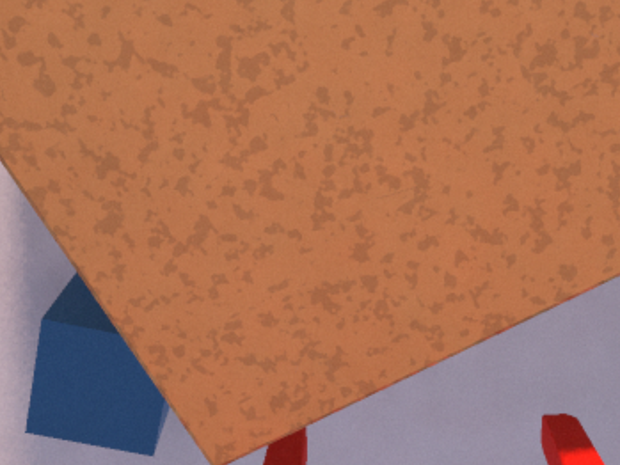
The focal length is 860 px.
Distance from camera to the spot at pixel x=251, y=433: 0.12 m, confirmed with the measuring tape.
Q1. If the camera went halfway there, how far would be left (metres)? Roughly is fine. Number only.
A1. 0.06

